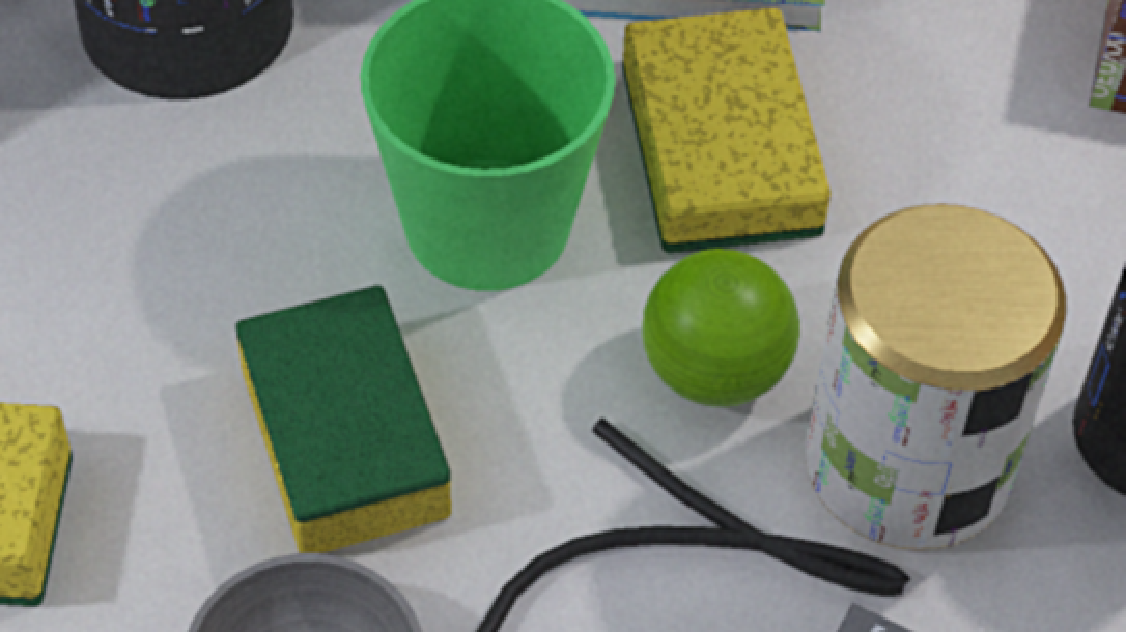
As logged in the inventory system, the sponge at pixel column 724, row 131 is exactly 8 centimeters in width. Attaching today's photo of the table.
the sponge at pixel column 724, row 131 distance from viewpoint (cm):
115.9
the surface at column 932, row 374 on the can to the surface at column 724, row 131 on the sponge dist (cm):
23.2
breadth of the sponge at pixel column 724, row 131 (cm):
8
